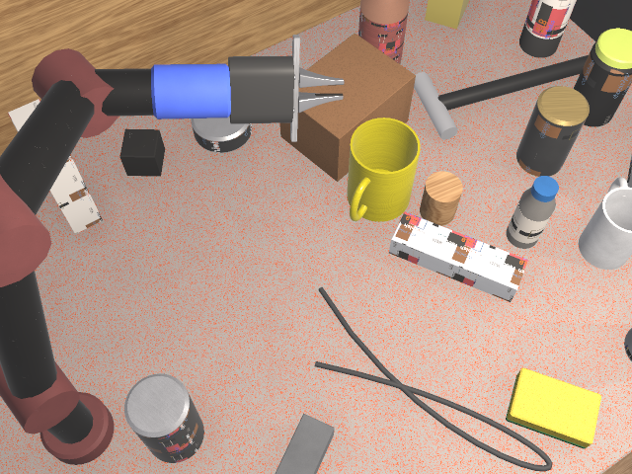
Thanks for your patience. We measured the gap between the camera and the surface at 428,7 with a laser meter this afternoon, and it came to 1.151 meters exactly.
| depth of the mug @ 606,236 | 0.896 meters |
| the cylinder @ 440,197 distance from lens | 0.934 meters |
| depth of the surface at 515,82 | 1.078 meters |
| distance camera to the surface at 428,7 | 1.151 meters |
